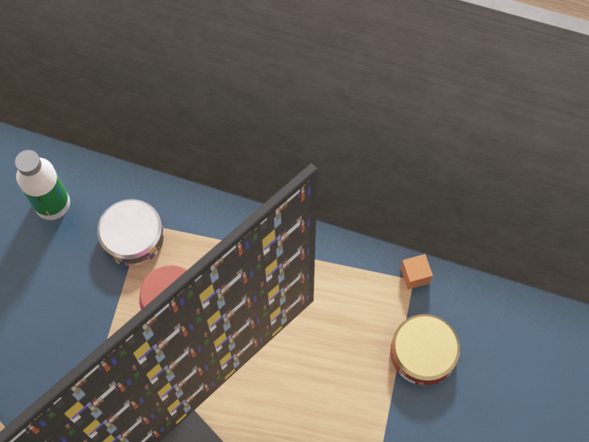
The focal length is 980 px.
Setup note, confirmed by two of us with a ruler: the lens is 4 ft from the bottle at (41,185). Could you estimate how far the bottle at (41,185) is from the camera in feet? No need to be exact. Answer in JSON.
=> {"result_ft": 4}
